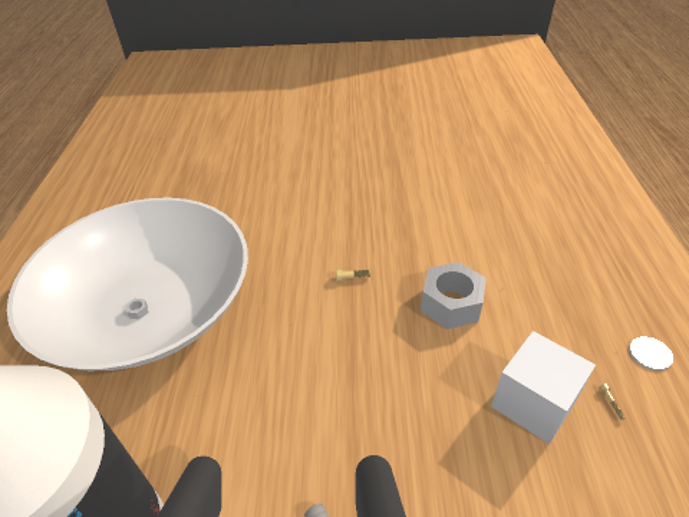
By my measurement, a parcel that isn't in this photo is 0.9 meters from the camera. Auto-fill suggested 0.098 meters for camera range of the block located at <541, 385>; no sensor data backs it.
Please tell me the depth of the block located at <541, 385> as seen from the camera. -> 0.274 meters.
